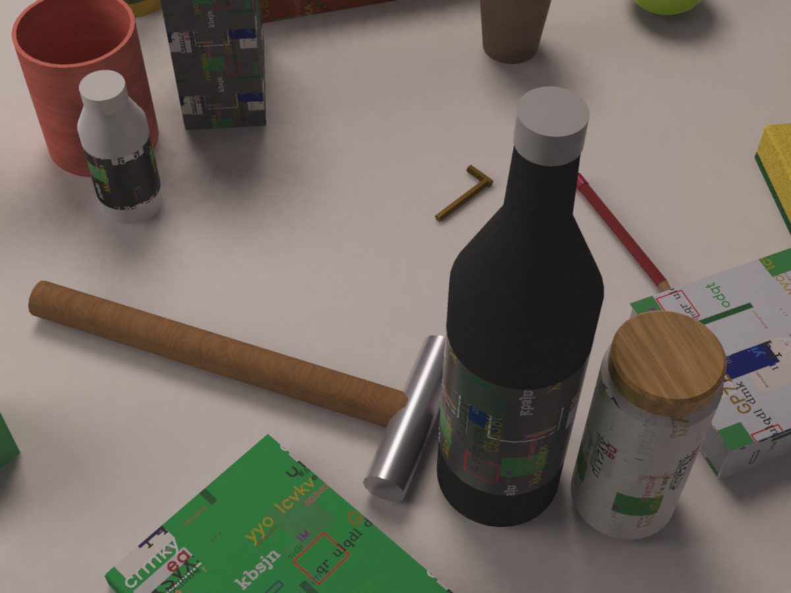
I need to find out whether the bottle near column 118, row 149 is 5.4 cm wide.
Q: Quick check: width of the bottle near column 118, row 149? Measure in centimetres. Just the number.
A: 4.5
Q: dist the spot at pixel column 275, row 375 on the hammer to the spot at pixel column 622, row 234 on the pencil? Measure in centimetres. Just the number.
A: 27.2
